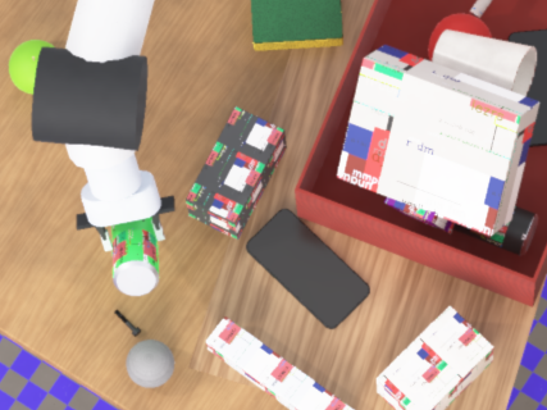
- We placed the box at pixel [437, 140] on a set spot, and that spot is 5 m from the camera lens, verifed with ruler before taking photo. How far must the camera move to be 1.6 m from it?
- 3.4 m
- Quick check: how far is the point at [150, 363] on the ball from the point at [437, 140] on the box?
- 0.42 m
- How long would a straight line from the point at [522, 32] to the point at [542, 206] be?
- 0.21 m
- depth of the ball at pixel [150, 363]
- 5.07 m
